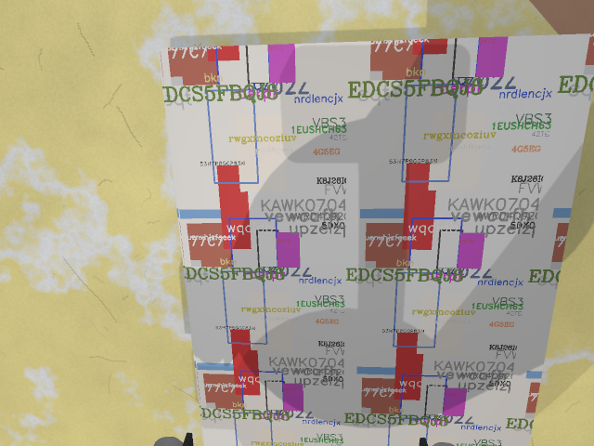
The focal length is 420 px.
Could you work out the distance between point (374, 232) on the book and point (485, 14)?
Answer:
7.2 cm
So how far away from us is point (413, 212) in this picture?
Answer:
13.3 cm
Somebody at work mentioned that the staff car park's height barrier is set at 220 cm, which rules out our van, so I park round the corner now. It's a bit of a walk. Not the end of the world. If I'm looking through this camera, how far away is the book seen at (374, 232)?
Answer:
13.6 cm
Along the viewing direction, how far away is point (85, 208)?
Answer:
15.3 cm
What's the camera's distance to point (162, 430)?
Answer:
18.2 cm
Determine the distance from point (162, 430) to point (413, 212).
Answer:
14 cm
